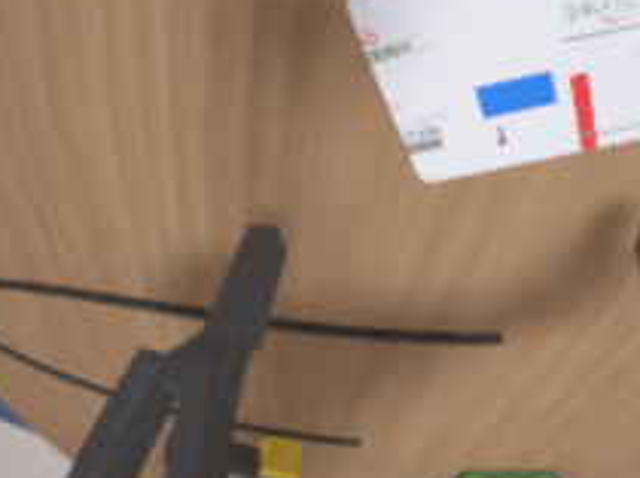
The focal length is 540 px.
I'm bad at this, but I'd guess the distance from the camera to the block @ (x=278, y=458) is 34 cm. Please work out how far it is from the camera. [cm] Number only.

31

